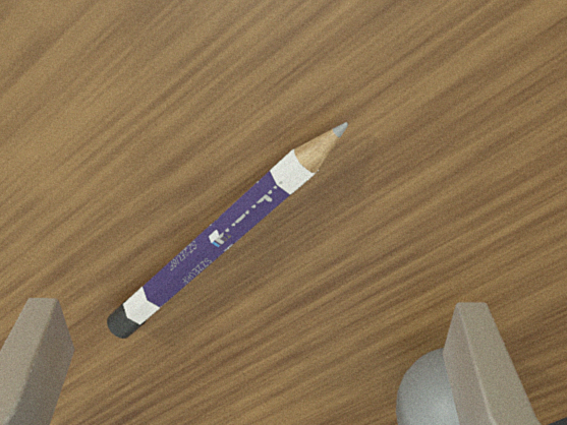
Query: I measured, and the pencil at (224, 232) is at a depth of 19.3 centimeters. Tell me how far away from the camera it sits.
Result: 19.3 centimeters.
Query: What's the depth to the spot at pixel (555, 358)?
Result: Approx. 25 centimeters.
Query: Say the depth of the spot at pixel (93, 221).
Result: Approx. 20.2 centimeters.
